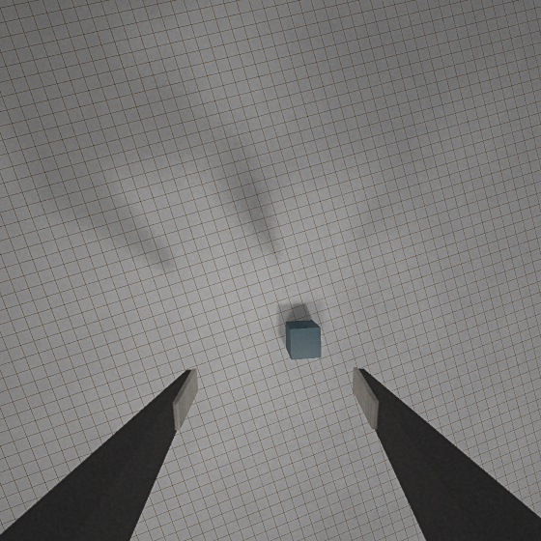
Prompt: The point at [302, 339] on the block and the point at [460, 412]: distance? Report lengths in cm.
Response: 15.9 cm

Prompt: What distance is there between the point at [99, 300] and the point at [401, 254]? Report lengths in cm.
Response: 22.9 cm

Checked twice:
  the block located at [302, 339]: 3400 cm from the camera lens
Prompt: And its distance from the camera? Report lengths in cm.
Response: It looks closer to 16.4 cm, so I'd double-check that 3400 cm.

